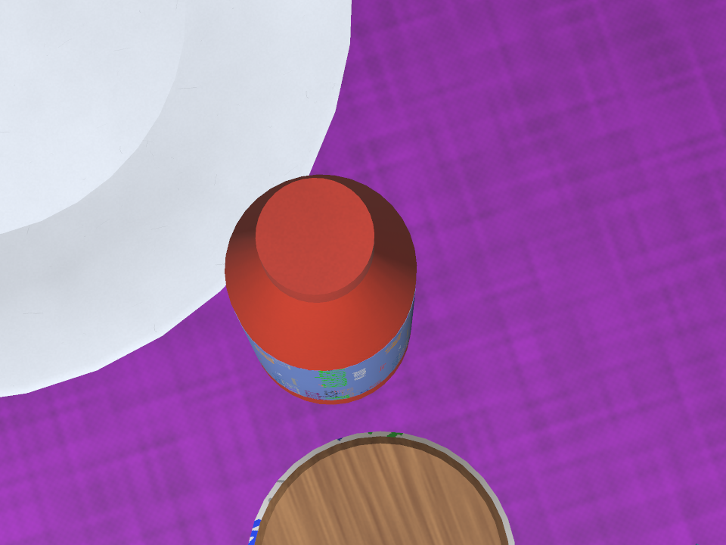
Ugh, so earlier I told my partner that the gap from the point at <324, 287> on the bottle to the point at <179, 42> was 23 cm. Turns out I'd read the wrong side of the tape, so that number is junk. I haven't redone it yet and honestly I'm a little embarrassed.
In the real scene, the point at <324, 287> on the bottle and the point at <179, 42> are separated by 20 cm, point to point.
